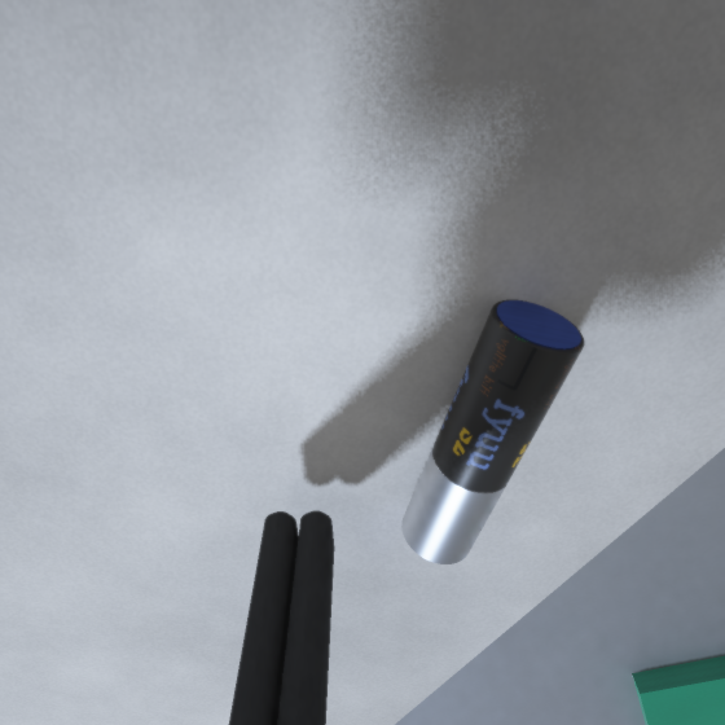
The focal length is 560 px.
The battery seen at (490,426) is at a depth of 0.09 metres.
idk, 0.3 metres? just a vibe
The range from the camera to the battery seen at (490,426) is 0.09 metres.
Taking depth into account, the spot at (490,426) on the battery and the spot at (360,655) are 0.1 metres apart.
